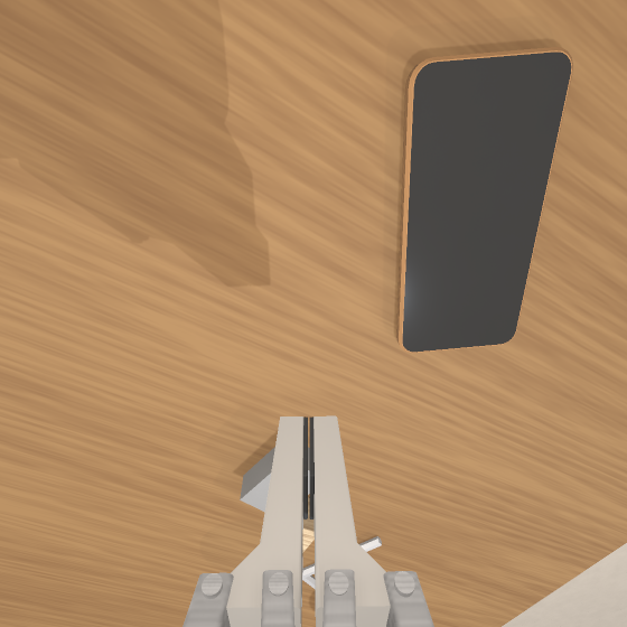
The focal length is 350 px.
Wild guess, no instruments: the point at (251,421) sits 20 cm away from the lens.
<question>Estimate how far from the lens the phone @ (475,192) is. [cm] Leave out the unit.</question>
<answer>17.6</answer>
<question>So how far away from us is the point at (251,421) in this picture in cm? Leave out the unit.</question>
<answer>24.7</answer>
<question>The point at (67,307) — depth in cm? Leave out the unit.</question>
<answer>20.2</answer>
